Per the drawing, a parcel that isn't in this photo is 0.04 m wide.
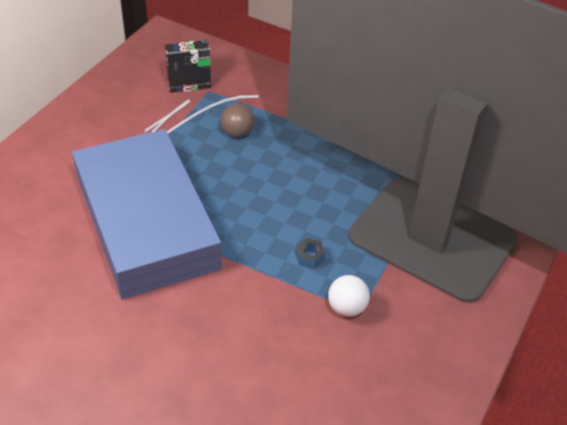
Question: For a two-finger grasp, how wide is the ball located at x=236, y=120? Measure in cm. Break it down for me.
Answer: Depth ~ 136.4 cm
Endpoints: (225, 109), (248, 132)
Size in the image = sqrt((248 - 225)**2 + (132 - 109)**2) = 33 px
Focal length ~ 820 px
Real size = depth * size in the image / focal length = 136.4 * 33 / 820 = 5.5 cm
